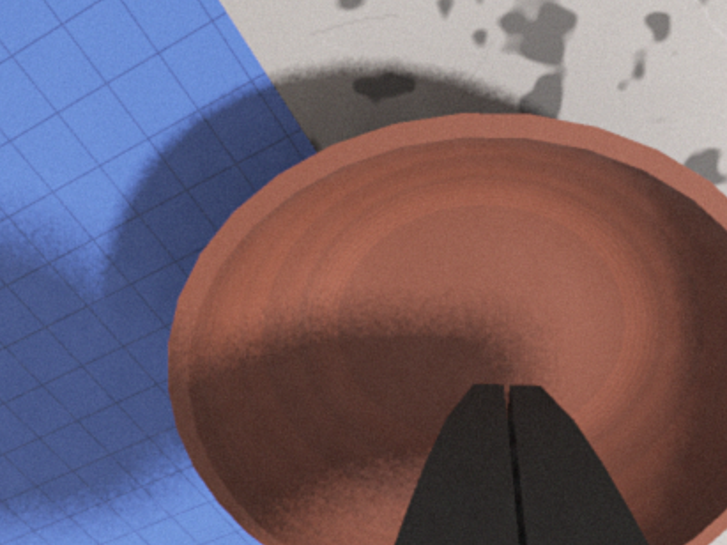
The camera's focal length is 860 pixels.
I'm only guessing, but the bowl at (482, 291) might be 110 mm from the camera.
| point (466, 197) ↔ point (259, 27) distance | 39 mm. |
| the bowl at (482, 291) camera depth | 141 mm. |
